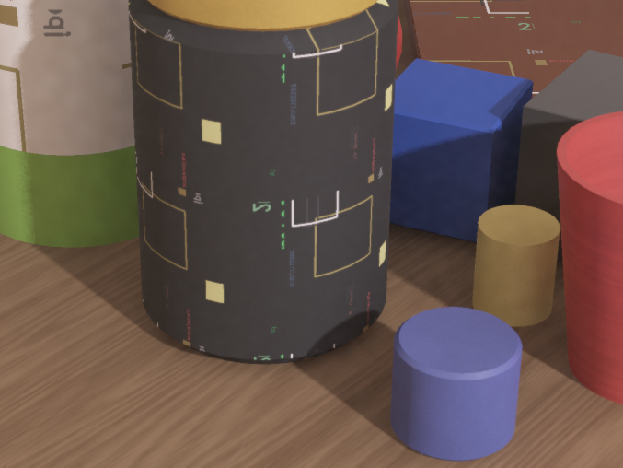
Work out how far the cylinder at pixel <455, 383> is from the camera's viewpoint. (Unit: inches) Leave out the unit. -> 19.4
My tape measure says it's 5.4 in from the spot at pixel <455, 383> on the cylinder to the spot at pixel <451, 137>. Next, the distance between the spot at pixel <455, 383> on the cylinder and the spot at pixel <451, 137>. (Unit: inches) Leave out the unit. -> 5.4
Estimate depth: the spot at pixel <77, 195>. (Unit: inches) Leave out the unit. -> 24.2
